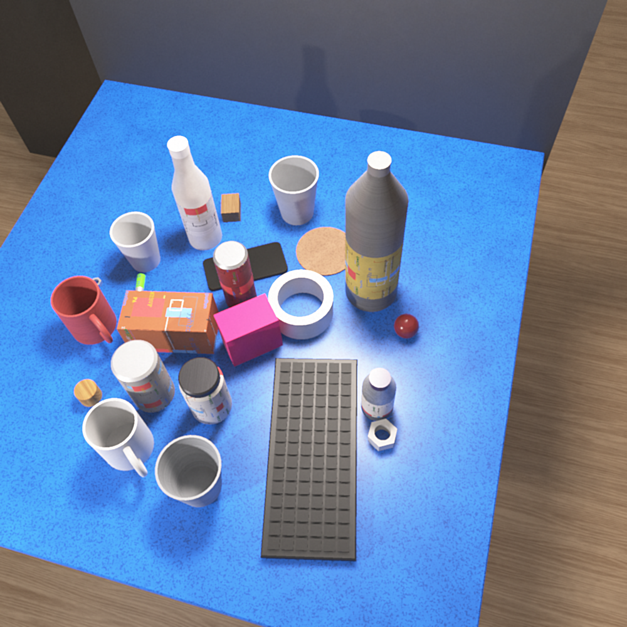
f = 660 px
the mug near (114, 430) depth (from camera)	1009 mm.
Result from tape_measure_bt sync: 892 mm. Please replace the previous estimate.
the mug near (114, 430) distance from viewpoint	892 mm.
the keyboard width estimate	114 mm.
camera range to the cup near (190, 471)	859 mm.
